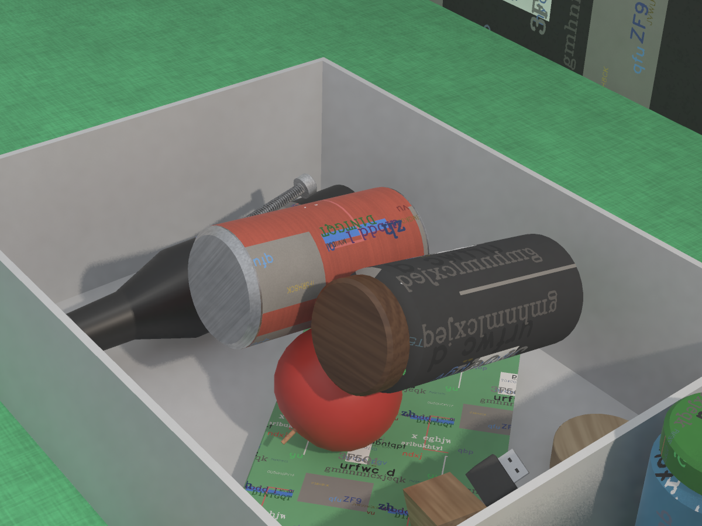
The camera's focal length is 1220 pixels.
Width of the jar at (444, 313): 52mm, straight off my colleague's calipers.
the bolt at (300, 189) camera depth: 677mm.
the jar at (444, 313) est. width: 52mm.
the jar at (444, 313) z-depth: 503mm.
